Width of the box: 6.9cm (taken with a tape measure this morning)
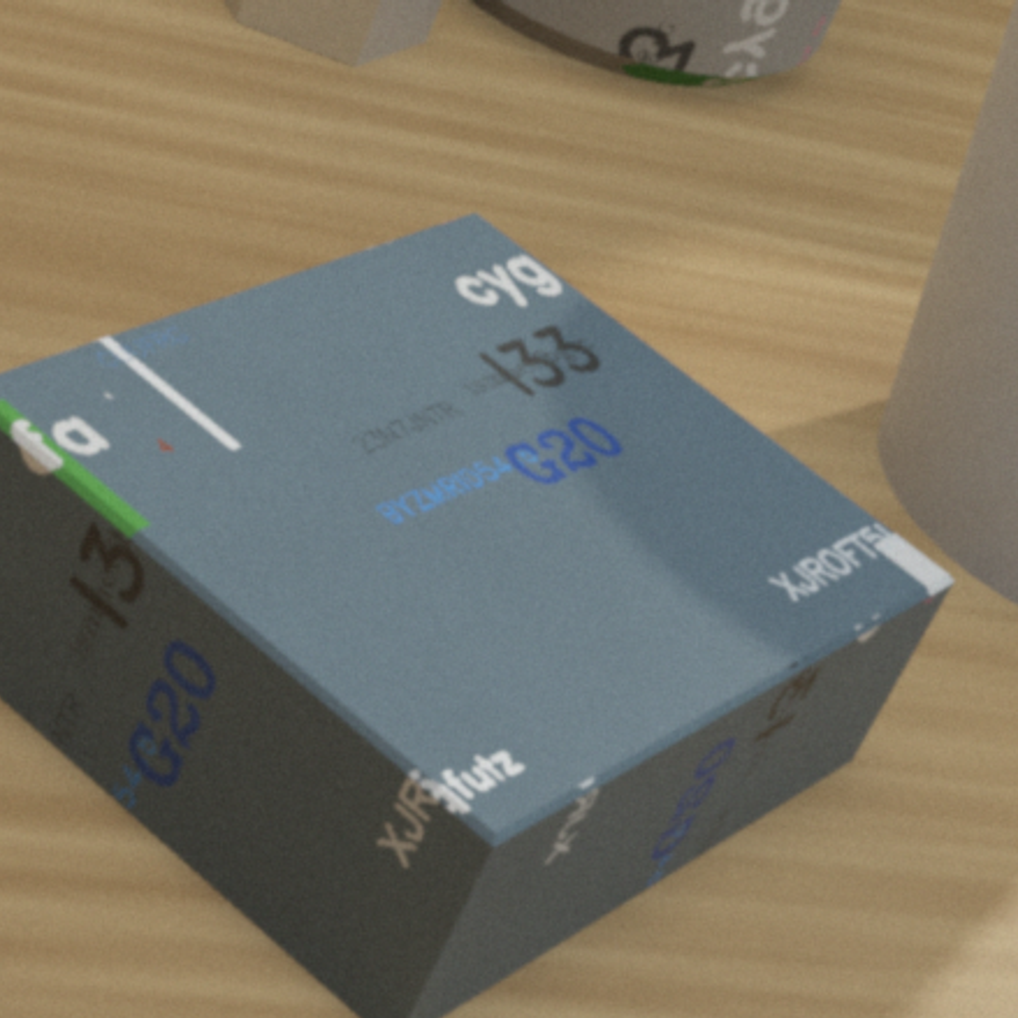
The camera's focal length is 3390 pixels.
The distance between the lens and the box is 27.8cm.
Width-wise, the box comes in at 6.9cm.
